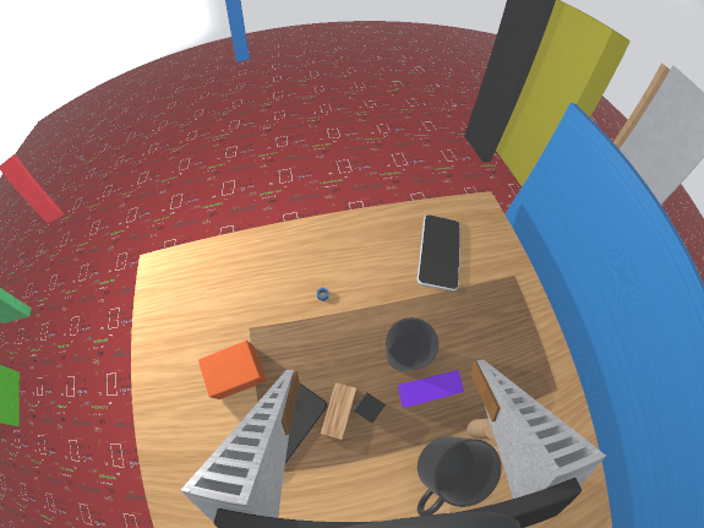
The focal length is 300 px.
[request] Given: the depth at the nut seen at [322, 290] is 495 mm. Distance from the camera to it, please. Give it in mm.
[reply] 495 mm
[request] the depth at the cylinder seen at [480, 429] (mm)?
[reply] about 341 mm
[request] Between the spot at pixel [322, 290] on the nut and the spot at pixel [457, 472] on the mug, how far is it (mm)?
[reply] about 367 mm
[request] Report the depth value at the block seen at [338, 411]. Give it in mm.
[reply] about 386 mm
